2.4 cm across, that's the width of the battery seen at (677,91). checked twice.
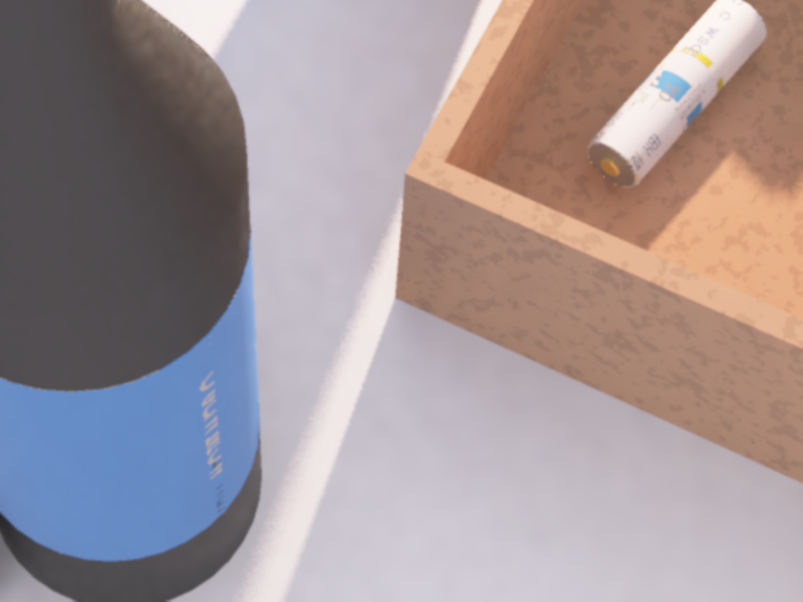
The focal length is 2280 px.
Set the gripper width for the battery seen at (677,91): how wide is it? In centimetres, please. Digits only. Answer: 2.4
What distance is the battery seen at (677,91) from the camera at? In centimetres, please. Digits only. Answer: 91.1
